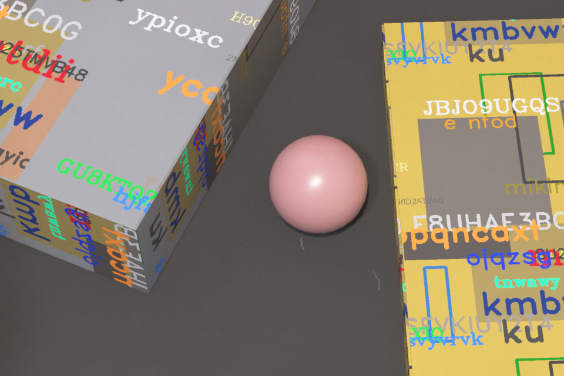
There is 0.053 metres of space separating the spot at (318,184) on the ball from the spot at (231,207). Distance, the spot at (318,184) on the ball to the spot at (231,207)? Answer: 0.053 metres.
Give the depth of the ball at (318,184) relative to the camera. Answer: 0.541 metres.
